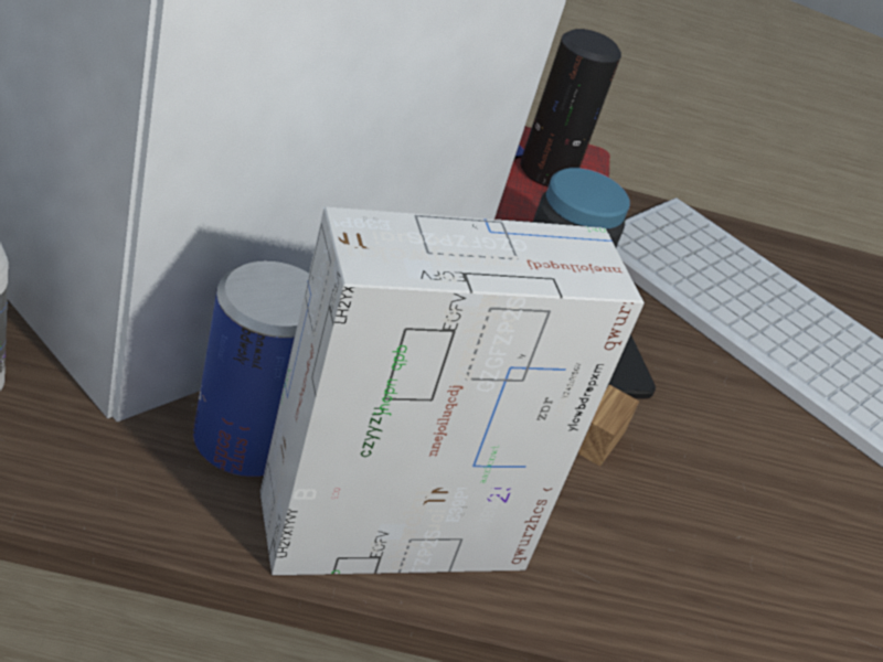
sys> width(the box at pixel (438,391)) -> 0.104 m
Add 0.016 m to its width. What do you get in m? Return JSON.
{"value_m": 0.12}
